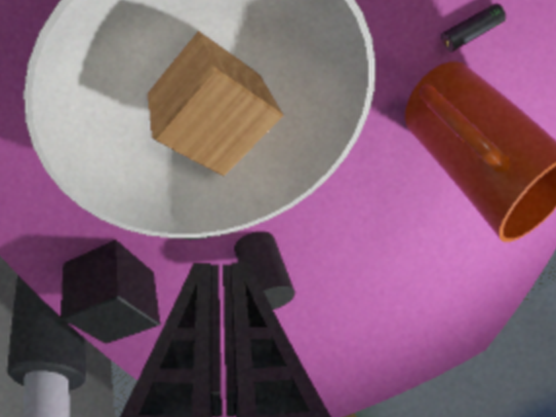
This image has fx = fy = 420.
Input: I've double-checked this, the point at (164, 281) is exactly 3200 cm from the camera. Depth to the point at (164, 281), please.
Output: Roughly 33.9 cm. The 3200 cm figure must have the wrong number or unit.
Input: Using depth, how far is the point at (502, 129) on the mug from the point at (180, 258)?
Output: ~24.5 cm
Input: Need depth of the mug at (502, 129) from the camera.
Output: ~21.5 cm
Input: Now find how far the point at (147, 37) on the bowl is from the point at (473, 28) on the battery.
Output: ~20.1 cm
